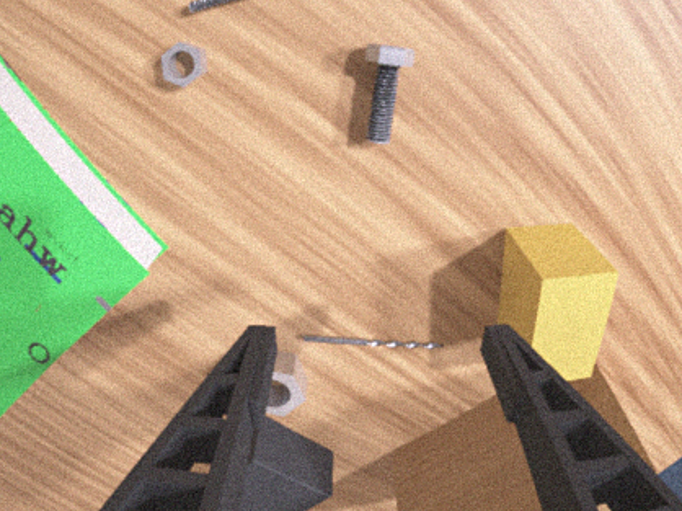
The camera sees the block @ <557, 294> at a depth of 12.5 centimetres.
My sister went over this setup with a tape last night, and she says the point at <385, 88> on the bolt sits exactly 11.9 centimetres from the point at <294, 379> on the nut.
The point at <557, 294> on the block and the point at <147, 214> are 15 centimetres apart.
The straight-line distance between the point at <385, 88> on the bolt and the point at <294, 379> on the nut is 11.9 centimetres.
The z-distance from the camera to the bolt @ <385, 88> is 13 centimetres.
